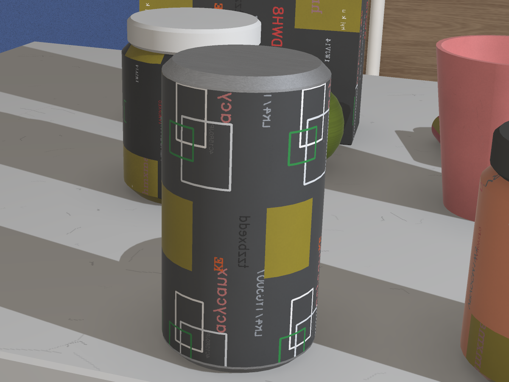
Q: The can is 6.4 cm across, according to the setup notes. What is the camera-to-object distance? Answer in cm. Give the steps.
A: Physical span ≈ 6.4 cm (your figure)
Endpoints: (161, 208), (323, 208)
Apparent span = 323 - 161 = 162 px
Focal length ≈ 930 px
Distance = focal length * physical span / apparent span = 930 * 6.4 / 162 = 36.7 cm
